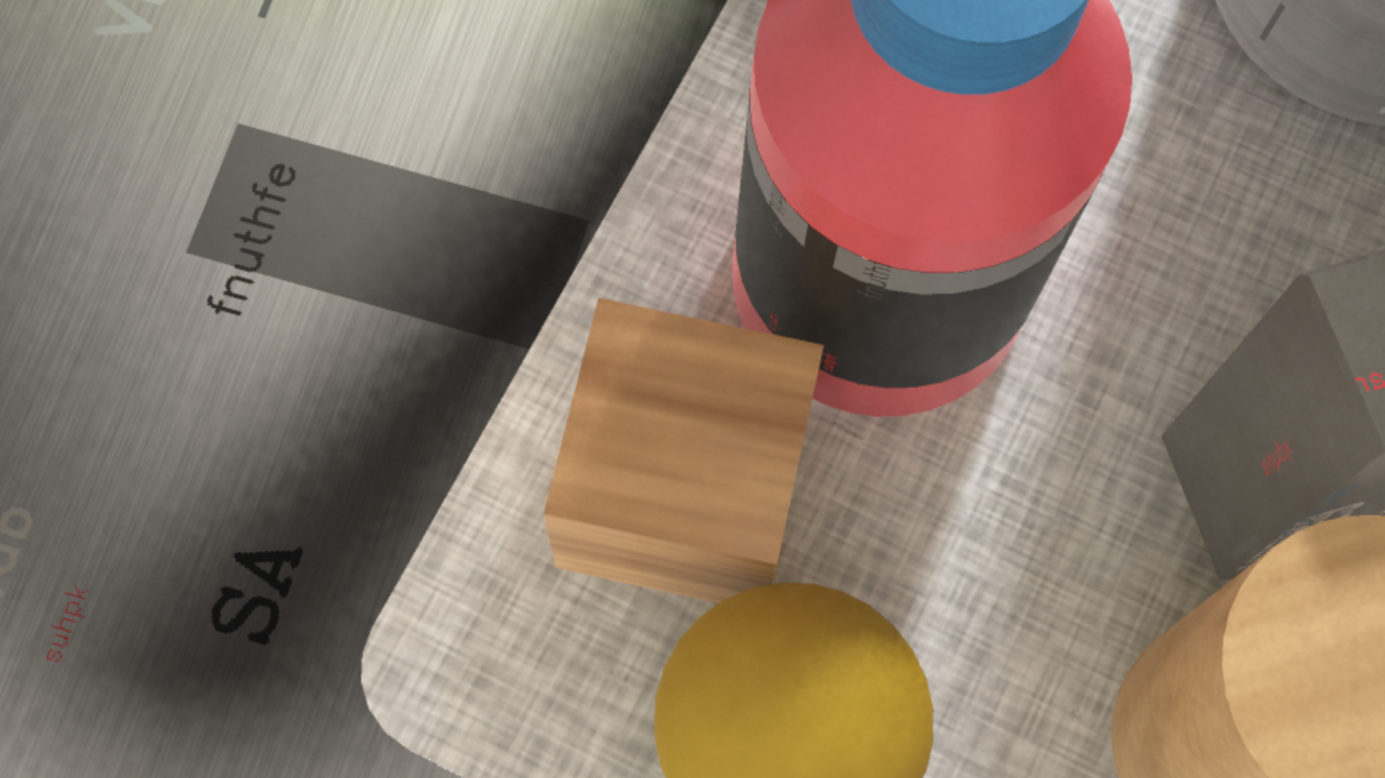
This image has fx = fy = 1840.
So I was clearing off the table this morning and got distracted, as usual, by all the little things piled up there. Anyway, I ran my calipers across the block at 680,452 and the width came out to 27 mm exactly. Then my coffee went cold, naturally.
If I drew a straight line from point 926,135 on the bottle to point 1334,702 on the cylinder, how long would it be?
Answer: 69 mm
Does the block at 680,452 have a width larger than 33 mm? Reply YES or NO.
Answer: NO
